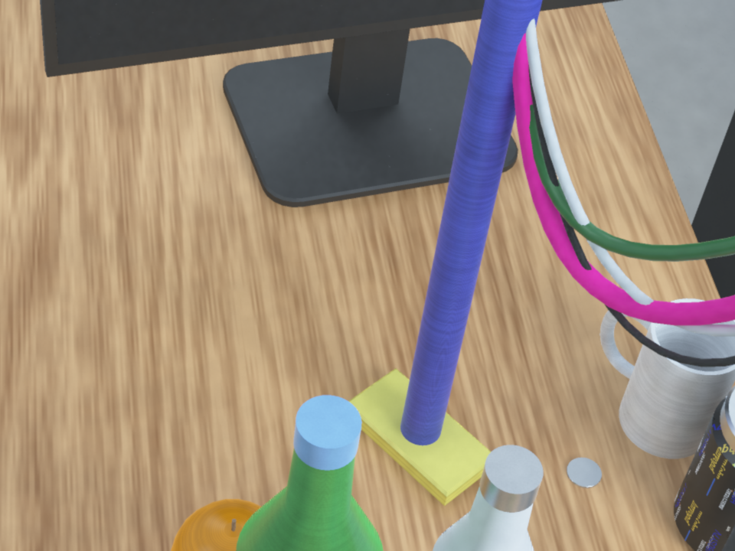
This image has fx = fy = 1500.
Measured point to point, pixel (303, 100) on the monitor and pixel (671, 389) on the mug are 42.5 cm apart.
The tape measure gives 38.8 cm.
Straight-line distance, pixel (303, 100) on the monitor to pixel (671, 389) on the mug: 38.8 cm.
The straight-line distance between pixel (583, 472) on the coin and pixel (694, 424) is 7.6 cm.
